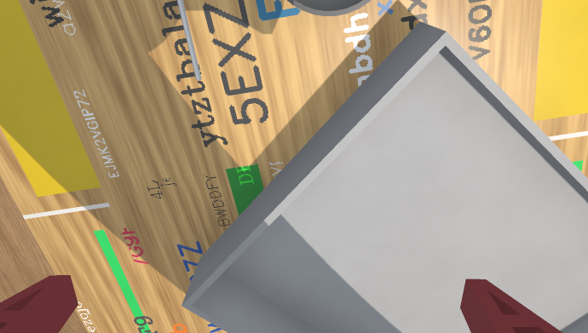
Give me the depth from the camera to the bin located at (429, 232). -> About 321 mm.
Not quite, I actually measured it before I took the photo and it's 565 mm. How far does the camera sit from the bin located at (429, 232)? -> 565 mm.
